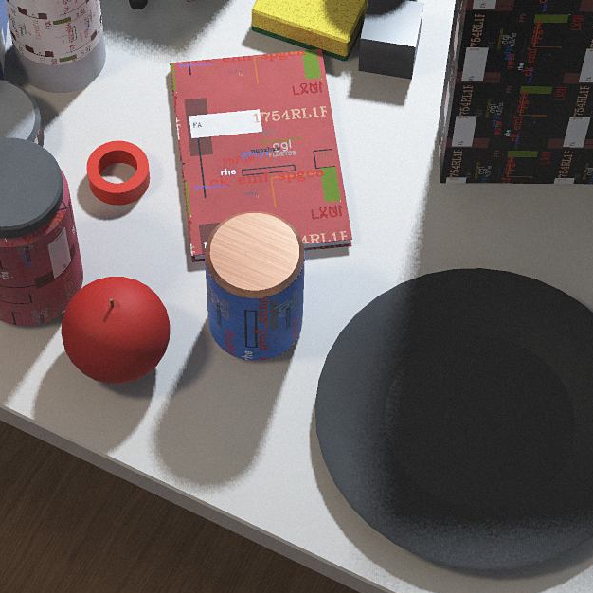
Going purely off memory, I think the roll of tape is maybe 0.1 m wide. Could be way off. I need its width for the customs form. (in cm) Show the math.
Distance ≈ 154.3 cm
Edges: (87, 173), (149, 173)
Size in the image = 149 - 87 = 62 px
Focal length ≈ 1910 px
True size = distance · size in the image / focal length = 154.3 · 62 / 1910 = 5.0 cm
